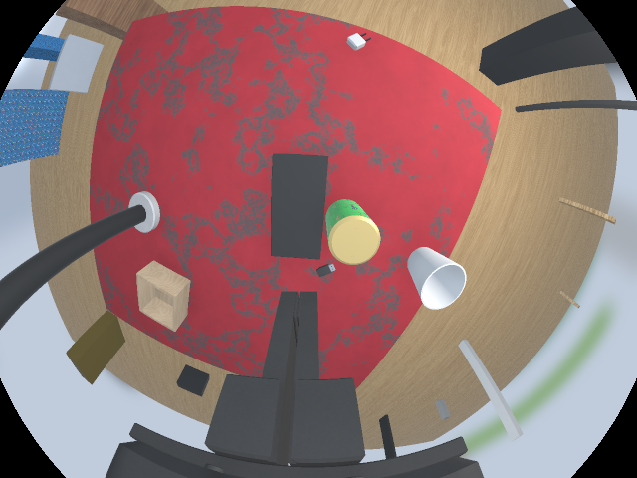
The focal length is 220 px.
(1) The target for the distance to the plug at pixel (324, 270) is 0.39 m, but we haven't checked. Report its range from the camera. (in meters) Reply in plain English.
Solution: It's about 0.405 m away.
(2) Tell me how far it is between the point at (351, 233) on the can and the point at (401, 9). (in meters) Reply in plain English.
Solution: Somewhere around 1.636 m.
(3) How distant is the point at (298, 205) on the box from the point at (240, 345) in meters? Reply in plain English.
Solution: Somewhere around 0.401 m.
